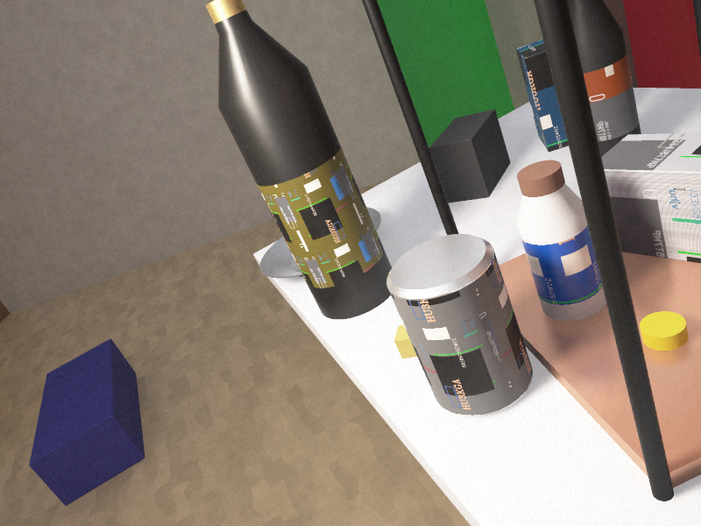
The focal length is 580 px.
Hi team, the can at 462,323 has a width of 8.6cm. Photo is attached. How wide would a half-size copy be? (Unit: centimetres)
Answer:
4.3cm
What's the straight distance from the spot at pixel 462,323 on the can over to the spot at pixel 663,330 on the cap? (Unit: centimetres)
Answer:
16cm
